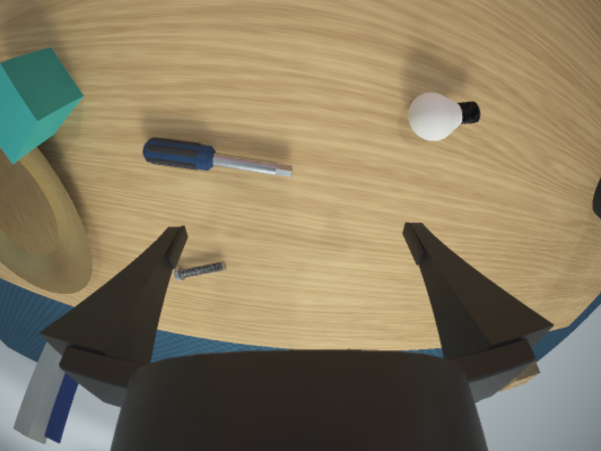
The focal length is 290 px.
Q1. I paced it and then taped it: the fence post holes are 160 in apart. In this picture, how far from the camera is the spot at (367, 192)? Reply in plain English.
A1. Approximately 7.8 in.

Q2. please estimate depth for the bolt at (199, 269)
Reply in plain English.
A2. 9.1 in from the camera.

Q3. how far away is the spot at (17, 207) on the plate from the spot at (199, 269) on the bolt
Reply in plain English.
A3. Looks like 8.3 in.

